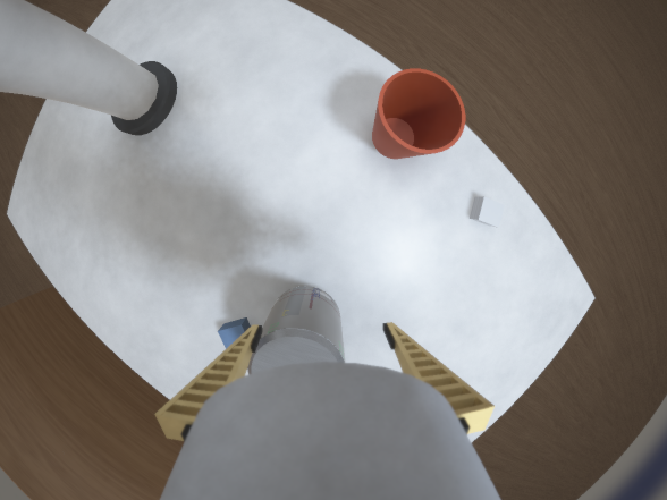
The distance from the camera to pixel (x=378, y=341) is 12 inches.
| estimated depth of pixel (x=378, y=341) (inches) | 12 |
